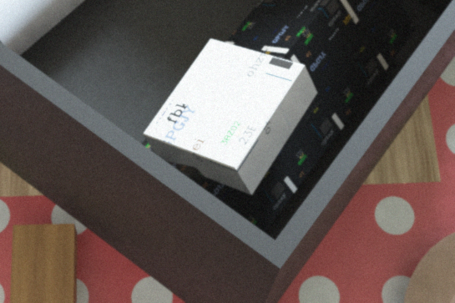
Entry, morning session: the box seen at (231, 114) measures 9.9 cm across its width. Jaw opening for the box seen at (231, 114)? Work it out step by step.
Real span = 9.9 cm (your figure)
Answer: 9.9 cm
